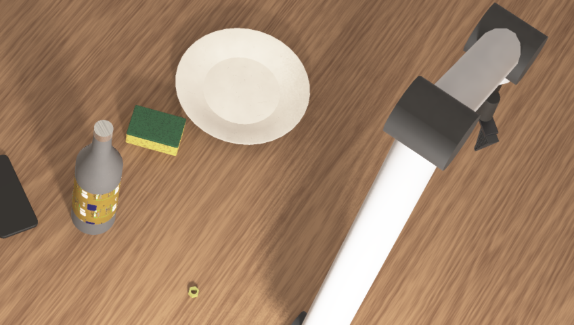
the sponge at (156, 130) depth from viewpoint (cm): 281
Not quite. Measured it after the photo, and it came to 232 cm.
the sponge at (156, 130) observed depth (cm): 232
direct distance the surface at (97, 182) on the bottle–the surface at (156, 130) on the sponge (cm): 22
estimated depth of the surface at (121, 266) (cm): 224
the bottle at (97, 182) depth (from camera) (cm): 212
